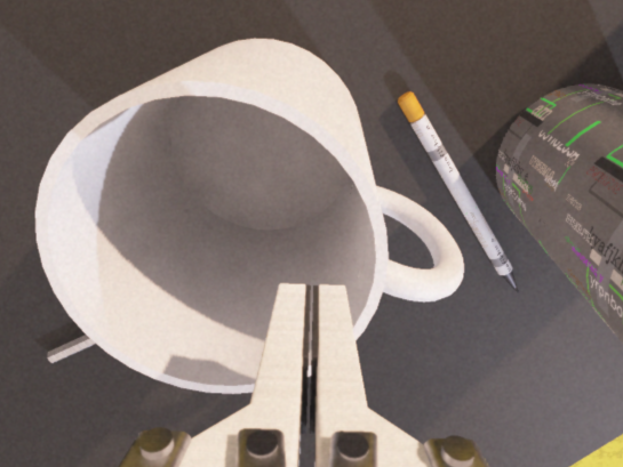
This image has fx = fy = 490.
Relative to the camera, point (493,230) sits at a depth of 0.24 m.
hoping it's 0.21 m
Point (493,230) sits 0.24 m from the camera.
